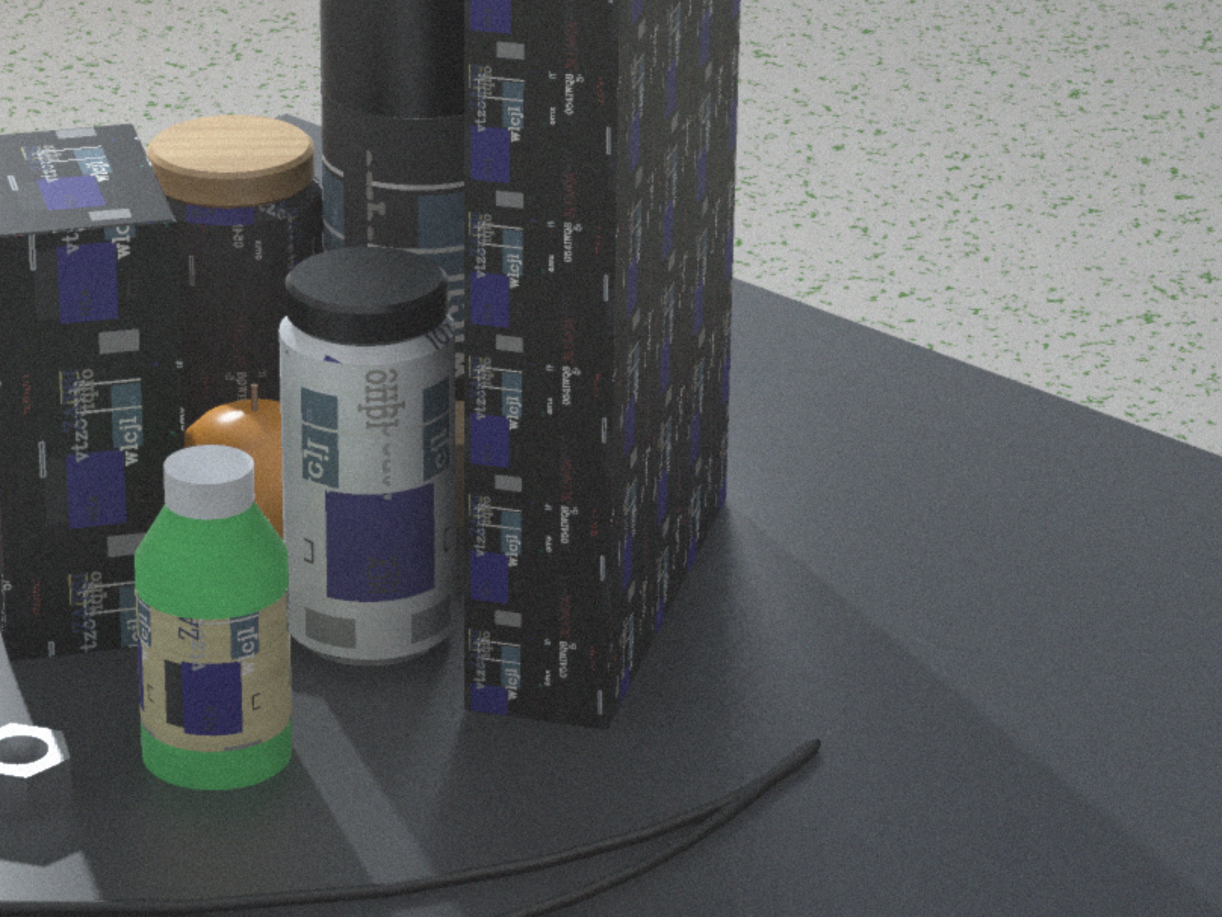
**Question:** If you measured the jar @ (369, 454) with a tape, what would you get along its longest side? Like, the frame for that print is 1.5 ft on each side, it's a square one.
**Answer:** 0.5 ft

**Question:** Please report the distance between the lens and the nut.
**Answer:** 4.5 ft

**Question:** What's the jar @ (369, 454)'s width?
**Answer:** 0.2 ft

